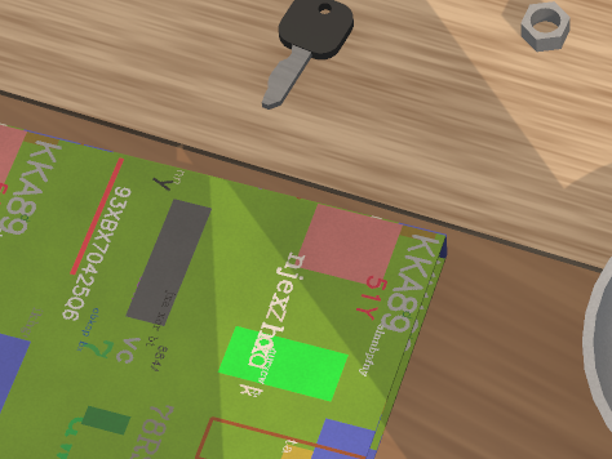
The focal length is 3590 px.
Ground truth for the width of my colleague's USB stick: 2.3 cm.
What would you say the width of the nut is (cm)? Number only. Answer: 1.4
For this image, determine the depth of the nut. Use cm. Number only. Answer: 106.4
